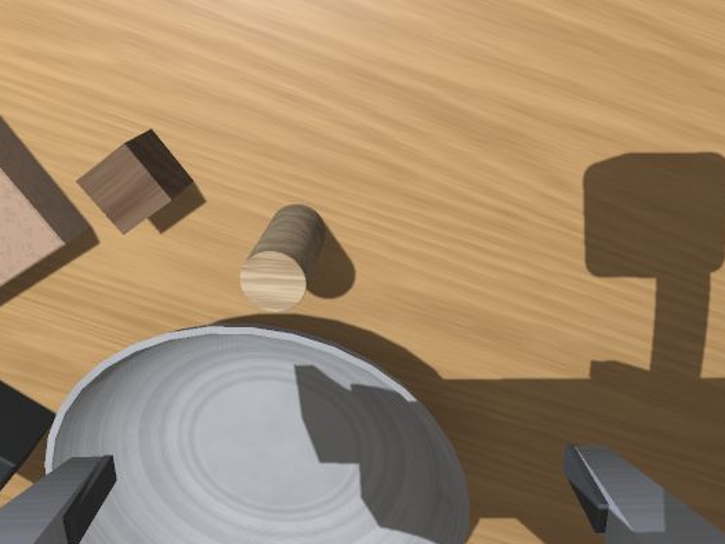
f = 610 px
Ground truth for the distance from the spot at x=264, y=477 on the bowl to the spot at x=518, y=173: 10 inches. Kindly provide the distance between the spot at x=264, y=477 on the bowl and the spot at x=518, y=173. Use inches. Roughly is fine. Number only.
10
